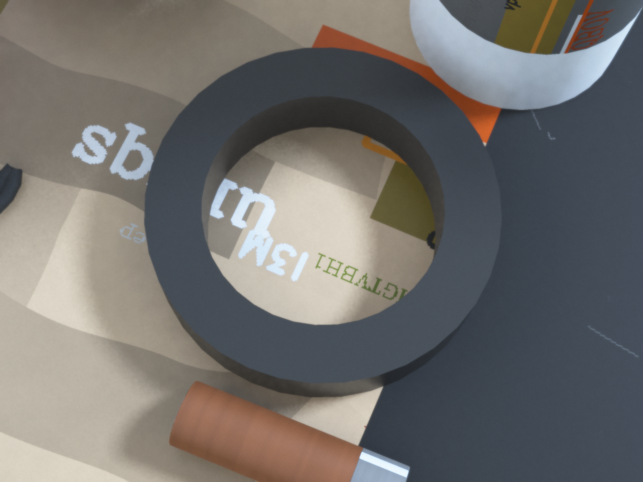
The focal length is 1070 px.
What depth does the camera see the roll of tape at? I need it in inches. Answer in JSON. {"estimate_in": 13.7}
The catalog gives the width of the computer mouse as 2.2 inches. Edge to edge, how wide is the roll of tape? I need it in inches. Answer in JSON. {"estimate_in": 4.4}
